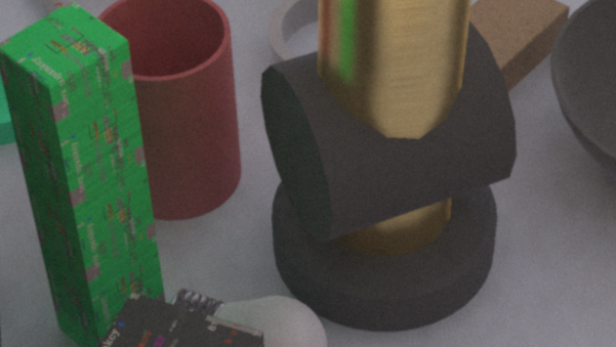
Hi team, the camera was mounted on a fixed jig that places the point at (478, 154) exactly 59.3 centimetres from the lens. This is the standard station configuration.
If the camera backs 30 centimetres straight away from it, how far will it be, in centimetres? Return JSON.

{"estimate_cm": 89.3}

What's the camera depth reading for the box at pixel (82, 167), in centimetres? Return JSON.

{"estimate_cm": 54.8}

